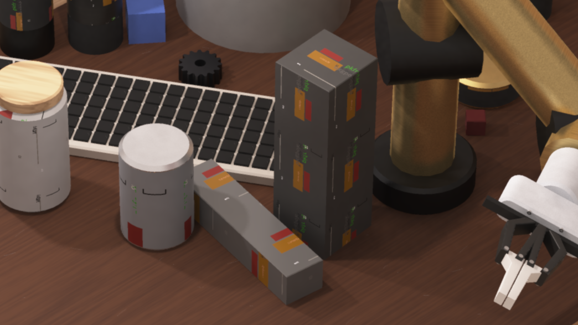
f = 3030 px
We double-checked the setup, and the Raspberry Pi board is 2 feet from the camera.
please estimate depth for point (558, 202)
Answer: 9.4 feet
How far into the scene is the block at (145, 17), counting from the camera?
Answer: 10.7 feet
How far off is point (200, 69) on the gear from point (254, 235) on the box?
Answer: 1 foot
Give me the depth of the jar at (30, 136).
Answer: 9.8 feet
